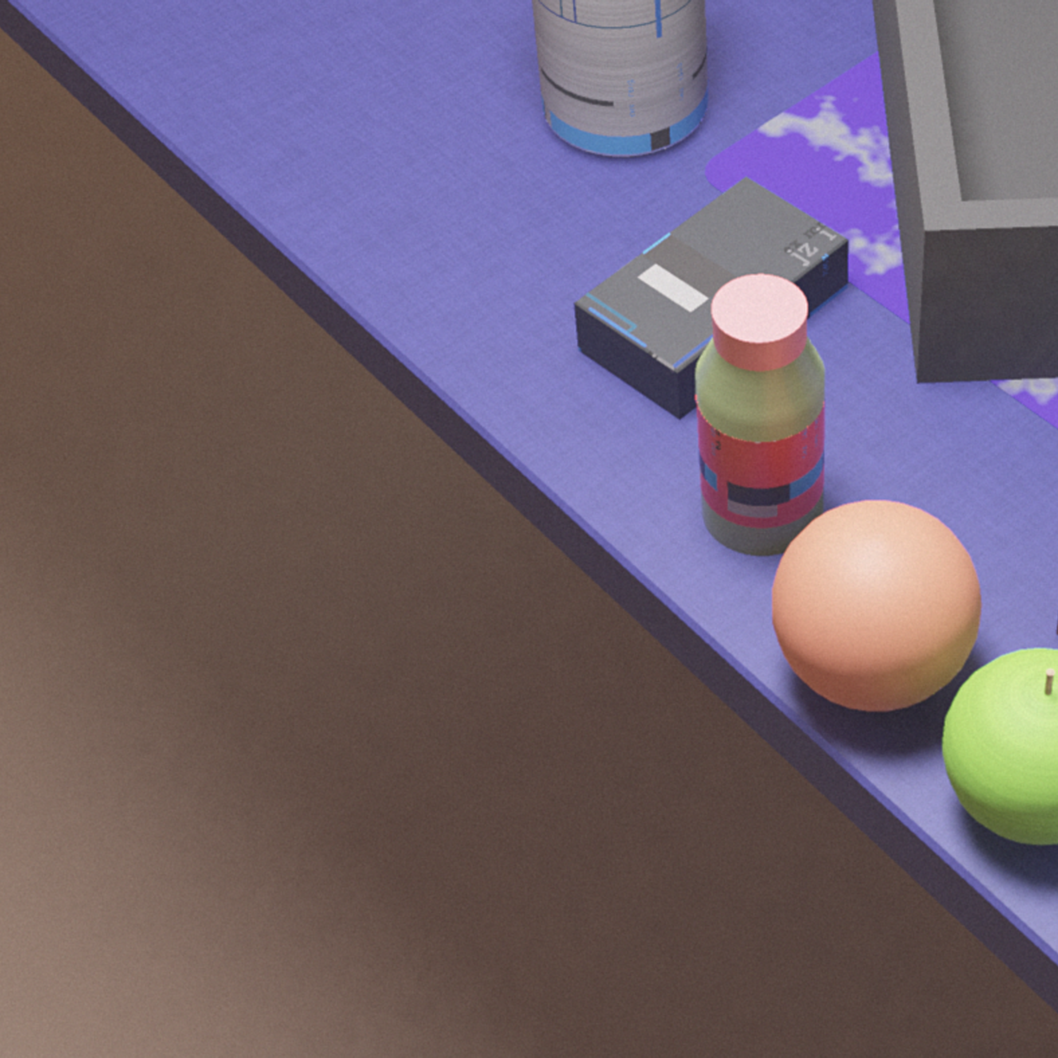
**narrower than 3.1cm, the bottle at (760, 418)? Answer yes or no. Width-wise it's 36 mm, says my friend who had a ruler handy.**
No.

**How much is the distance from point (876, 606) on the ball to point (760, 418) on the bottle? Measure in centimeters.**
6.9

